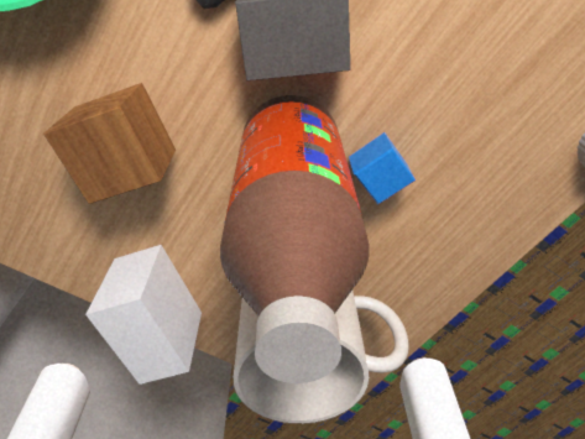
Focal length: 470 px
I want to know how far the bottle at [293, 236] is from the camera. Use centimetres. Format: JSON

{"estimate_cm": 18.3}

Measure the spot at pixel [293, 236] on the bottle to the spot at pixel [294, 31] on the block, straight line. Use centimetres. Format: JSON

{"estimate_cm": 12.8}

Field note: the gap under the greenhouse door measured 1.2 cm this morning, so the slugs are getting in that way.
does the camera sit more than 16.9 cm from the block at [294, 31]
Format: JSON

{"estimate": true}

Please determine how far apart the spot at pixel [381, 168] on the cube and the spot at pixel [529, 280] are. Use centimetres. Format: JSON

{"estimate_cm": 136.8}

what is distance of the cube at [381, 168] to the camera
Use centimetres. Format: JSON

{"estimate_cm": 30.2}

